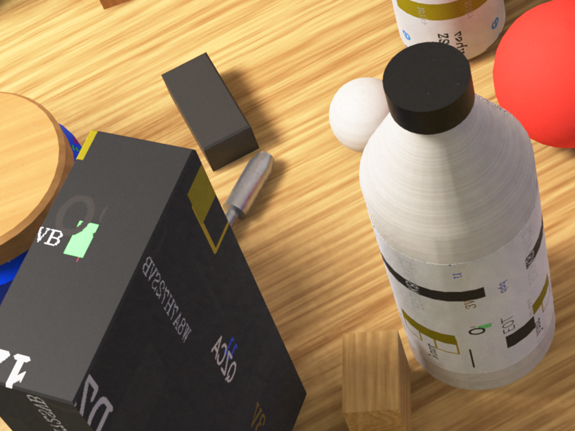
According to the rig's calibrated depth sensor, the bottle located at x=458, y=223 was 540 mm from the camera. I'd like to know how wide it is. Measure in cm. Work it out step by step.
Depth: about 54.0 cm (given)
Opposite edges: (372, 227), (540, 203)
Span in the image = sqrt((540 - 372)^2 + (227 - 203)^2) = 170 px
Focal length: about 1460 px
Physical span = depth * span in the image / focal length = 54.0 * 170 / 1460 = 6.3 cm
